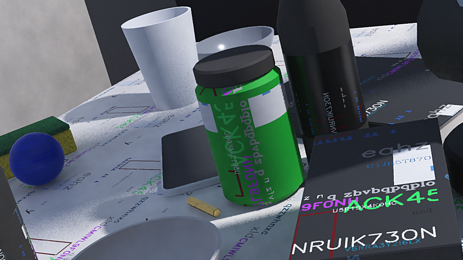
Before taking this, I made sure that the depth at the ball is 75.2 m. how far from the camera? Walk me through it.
75.2 m can't be right, so I'll go by the picture.
True size ~ 5.6 cm
Edges: (8, 158), (64, 158)
Size in pixels = 64 - 8 = 56 px
Focal length ~ 720 px
Distance = focal length * true size / size in pixels = 720 * 5.6 / 56 = 72.0 cm
